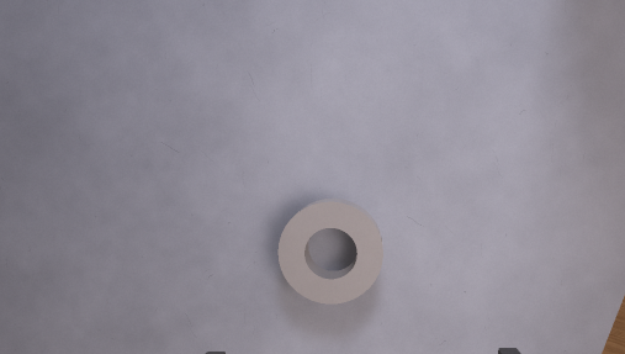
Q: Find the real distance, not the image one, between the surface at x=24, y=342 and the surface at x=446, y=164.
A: 29.8cm.
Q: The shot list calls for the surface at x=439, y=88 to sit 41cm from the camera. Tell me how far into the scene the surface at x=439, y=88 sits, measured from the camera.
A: 29.2cm.
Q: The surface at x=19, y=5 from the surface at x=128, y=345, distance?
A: 21.6cm.
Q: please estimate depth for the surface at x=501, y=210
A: 29.1cm.
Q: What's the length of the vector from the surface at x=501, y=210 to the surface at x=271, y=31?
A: 18.1cm.
